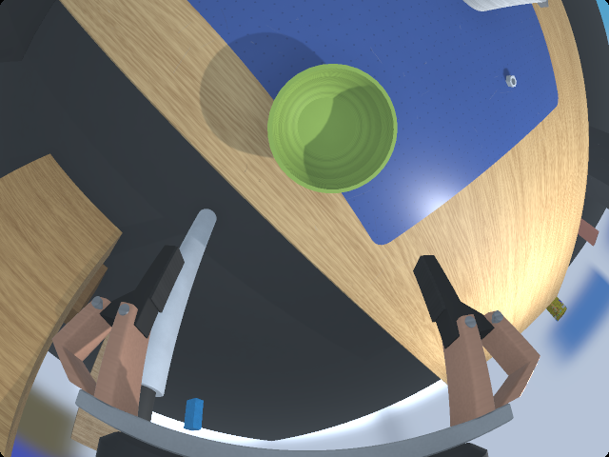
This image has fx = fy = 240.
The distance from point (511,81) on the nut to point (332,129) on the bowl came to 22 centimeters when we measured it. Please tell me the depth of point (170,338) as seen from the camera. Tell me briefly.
That's 44.8 centimeters.
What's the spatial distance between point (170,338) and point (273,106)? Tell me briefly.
Straight line: 54.7 centimeters.
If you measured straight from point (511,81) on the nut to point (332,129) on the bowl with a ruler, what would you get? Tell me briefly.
The answer is 22 centimeters.
